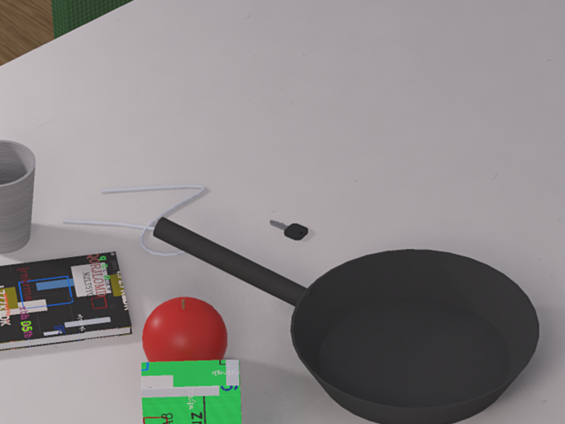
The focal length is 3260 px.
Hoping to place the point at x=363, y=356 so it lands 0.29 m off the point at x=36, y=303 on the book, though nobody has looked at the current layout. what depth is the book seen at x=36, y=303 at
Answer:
3.24 m.
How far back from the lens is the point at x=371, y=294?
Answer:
3.24 m.
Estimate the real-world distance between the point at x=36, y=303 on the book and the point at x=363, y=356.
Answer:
0.33 m.
